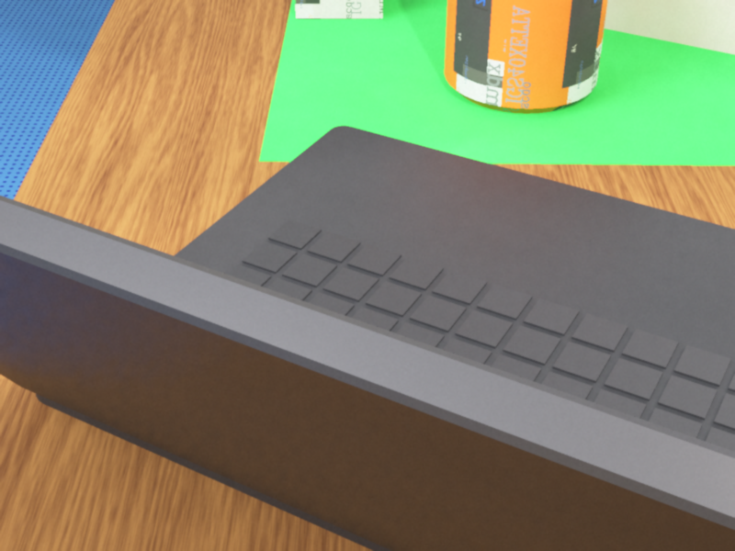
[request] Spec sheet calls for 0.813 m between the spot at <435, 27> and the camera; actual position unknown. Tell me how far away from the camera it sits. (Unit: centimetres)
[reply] 65.5
